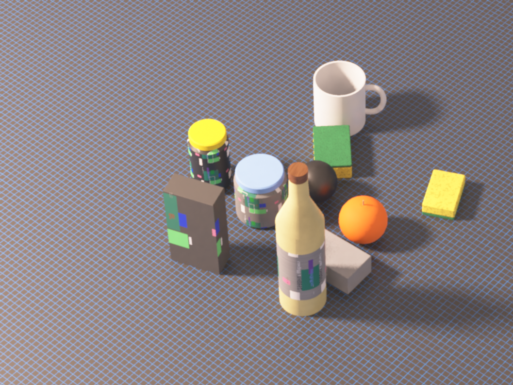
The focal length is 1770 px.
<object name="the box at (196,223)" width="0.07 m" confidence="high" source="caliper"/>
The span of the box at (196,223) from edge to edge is 0.07 m.
